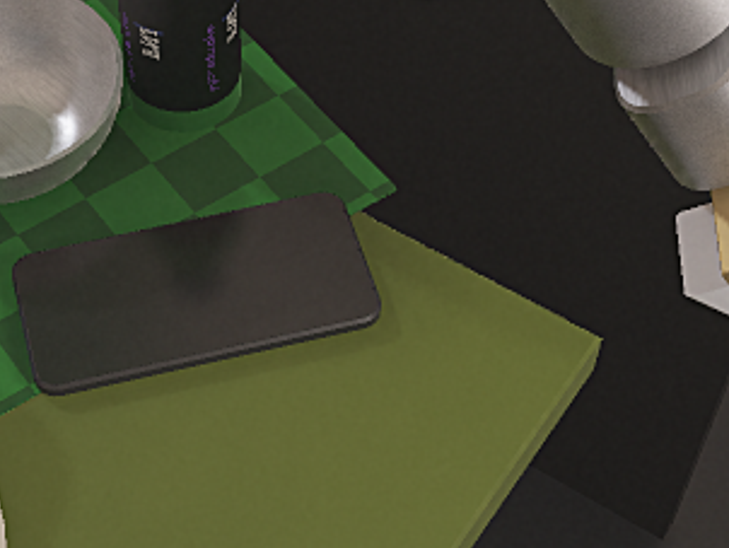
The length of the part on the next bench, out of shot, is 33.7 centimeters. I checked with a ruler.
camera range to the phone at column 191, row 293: 75.4 centimeters
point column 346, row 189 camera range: 80.4 centimeters
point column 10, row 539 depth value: 68.8 centimeters
